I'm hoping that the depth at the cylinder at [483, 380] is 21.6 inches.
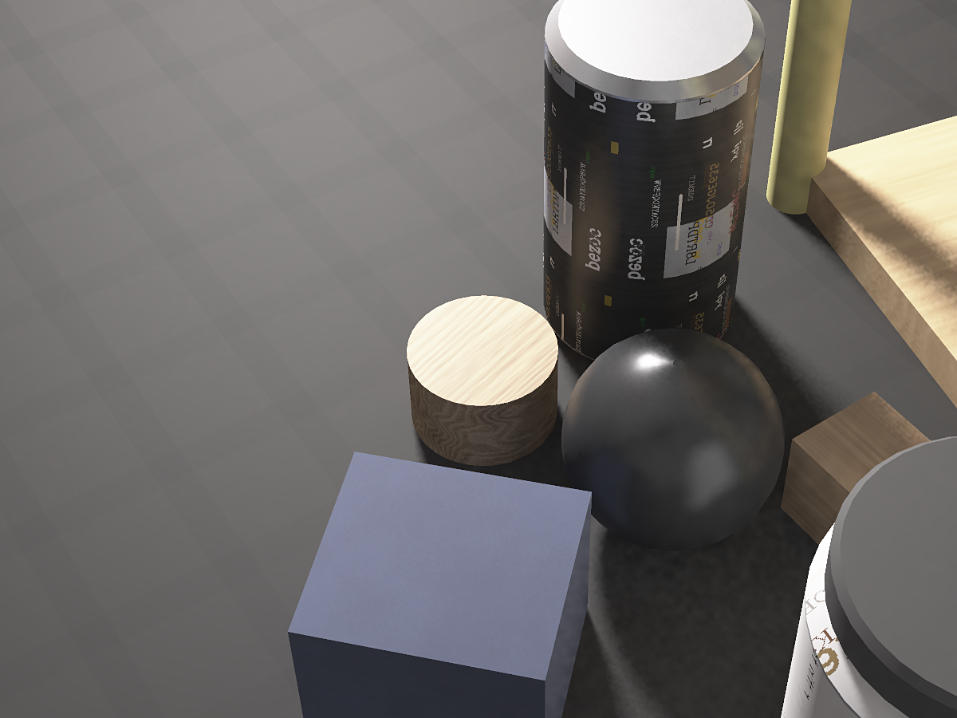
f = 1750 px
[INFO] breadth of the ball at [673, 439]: 2.4 inches
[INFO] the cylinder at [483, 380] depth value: 21.7 inches
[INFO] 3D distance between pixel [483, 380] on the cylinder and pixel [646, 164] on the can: 3.4 inches
